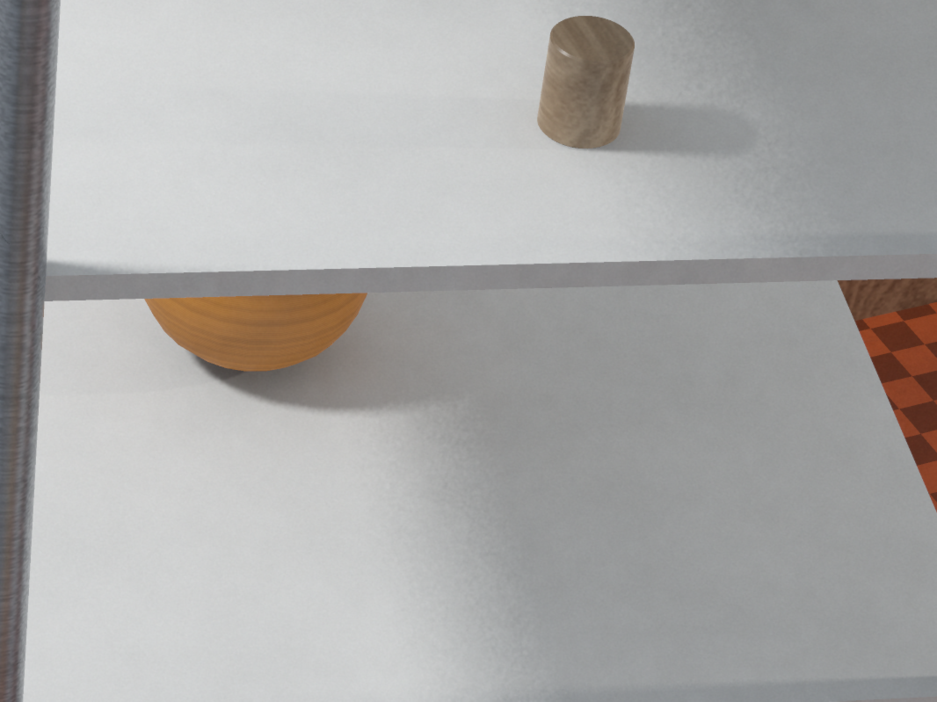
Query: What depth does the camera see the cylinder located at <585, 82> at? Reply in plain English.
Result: Close to 78.3 cm.
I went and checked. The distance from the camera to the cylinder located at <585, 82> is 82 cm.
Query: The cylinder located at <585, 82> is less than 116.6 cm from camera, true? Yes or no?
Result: Yes.
